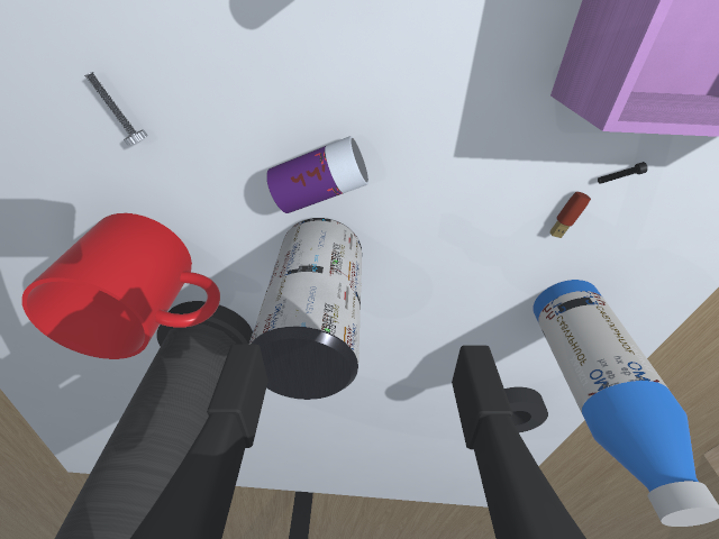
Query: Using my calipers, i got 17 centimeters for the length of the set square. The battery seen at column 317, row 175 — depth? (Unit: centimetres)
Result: The depth is 23 centimeters.
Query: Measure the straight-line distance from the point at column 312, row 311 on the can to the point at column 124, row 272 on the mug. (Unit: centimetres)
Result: Somewhere around 14 centimeters.
